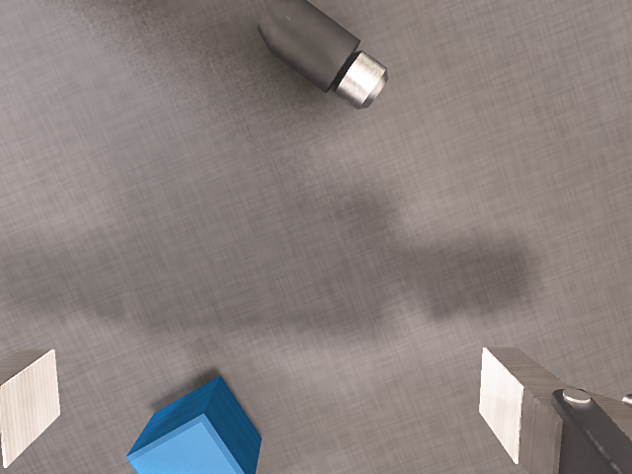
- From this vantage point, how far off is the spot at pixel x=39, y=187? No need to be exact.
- approx. 16cm
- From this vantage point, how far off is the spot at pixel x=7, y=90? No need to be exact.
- approx. 16cm
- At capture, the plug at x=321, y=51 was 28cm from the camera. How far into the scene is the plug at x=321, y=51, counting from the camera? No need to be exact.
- 28cm
